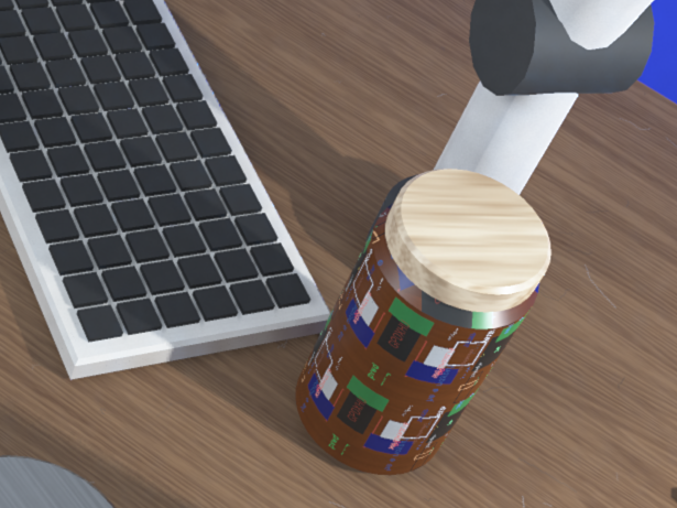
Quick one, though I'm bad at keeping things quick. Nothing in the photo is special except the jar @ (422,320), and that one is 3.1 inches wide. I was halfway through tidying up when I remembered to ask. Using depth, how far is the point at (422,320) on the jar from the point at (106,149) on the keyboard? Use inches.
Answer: approx. 9.7 inches
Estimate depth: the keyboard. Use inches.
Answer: approx. 35.7 inches
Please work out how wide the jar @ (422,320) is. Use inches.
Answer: 3.1 inches
